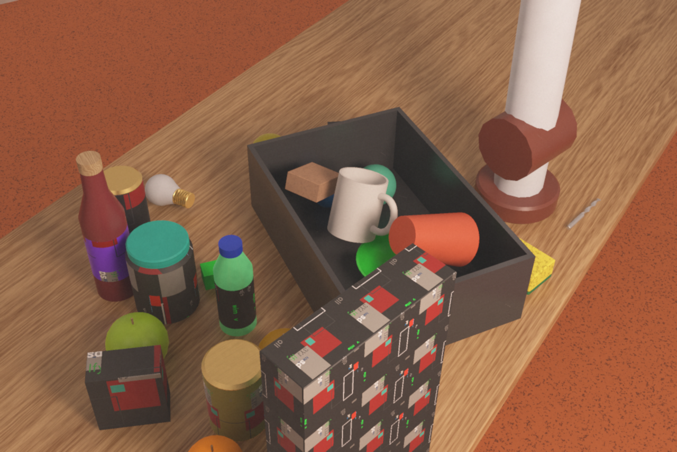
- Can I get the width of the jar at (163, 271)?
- roughly 0.085m
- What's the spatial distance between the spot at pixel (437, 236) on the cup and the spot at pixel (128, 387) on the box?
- That's roughly 0.43m.
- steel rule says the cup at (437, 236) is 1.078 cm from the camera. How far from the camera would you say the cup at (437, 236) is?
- About 1.078m, going by the photo. Is 1.078 cm a typo?
